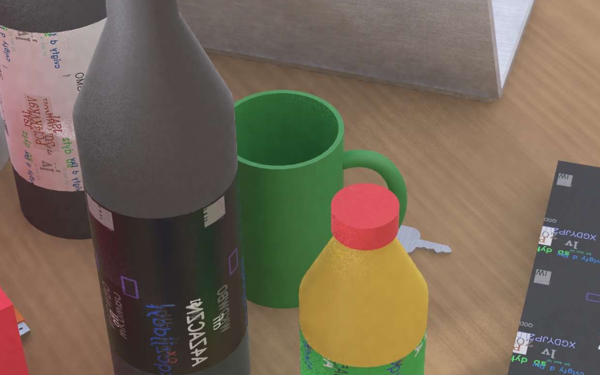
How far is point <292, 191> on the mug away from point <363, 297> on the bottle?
14.6 centimeters
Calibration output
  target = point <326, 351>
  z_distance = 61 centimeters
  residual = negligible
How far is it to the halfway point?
30.5 centimeters
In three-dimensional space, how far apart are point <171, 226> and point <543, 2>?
49.5 centimeters
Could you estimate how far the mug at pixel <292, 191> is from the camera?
72.6 centimeters
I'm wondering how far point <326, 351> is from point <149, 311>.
10.3 centimeters
